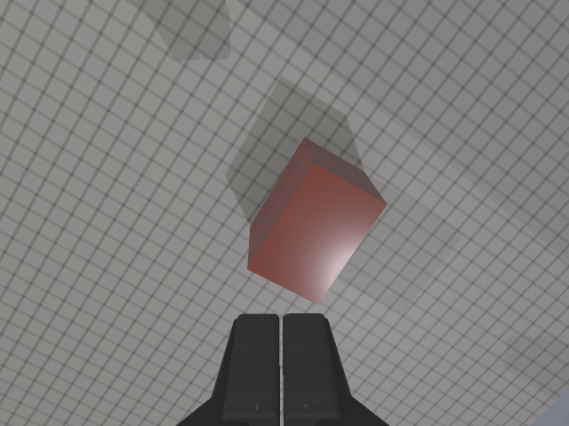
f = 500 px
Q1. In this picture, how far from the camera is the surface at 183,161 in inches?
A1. The distance between the lens and the surface at 183,161 is 8.8 in.

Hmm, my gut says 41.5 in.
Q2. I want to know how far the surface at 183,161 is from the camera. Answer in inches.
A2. The distance from the camera to the surface at 183,161 is 8.8 in.

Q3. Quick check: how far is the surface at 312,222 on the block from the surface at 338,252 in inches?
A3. The Euclidean distance from the surface at 312,222 on the block to the surface at 338,252 measures 0.6 in.

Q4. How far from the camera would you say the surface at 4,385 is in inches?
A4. The depth at the surface at 4,385 is 10.3 in.

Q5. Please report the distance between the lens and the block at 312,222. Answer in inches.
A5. The depth of the block at 312,222 is 7.4 in.

